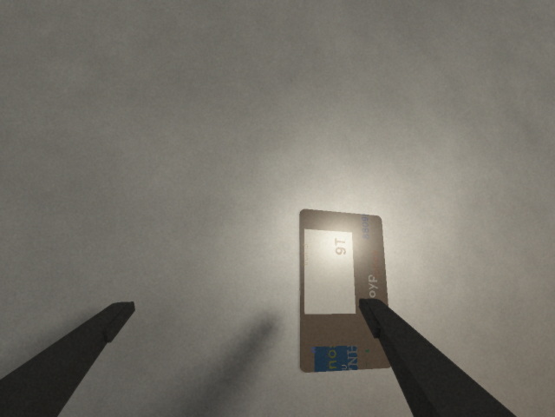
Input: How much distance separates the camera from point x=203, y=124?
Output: The depth is 0.169 meters.
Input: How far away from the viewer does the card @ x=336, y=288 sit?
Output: That's 0.164 meters.
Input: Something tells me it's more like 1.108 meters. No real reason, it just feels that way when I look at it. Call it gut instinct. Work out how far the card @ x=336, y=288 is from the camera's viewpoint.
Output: The depth is 0.164 meters.
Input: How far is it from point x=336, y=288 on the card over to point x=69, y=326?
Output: It comes to 0.129 meters.
